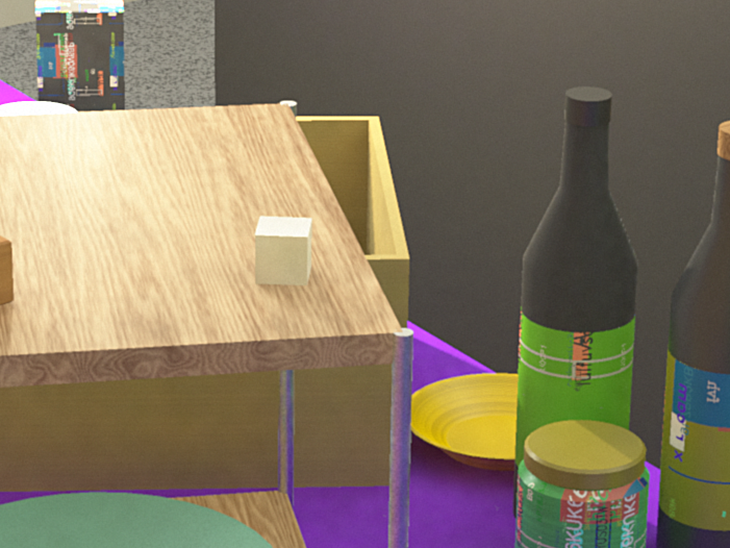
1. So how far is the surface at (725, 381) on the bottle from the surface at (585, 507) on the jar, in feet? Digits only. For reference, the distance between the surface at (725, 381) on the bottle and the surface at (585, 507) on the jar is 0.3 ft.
0.3
